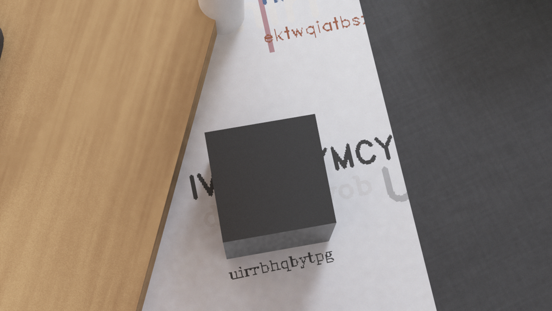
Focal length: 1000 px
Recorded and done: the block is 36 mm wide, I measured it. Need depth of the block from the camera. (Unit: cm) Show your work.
True size = 3.6 cm (given)
Opposite edges: (214, 196), (327, 176)
Size in the image = √((327 - 214)² + (196 - 176)²) = 115 px
Depth = focal length · true size / size in the image = 1000 · 3.6 / 115 = 31.3 cm
